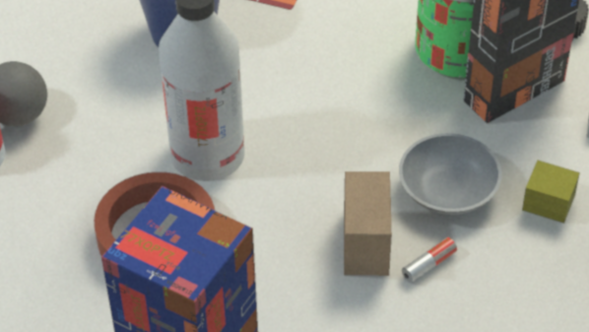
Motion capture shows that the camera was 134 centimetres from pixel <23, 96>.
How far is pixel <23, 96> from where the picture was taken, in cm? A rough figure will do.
134 centimetres.
